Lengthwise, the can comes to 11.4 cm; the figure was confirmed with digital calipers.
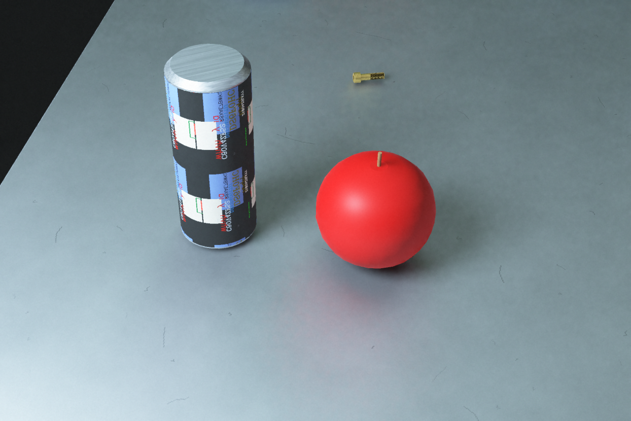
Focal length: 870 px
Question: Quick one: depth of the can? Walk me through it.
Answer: Real size = 11.4 cm (from the question)
Opposite edges: (204, 44), (227, 247)
Size in the image = √((227 - 204)² + (247 - 44)²) = 204 px
Depth = focal length · real size / size in the image = 870 · 11.4 / 204 = 48.6 cm
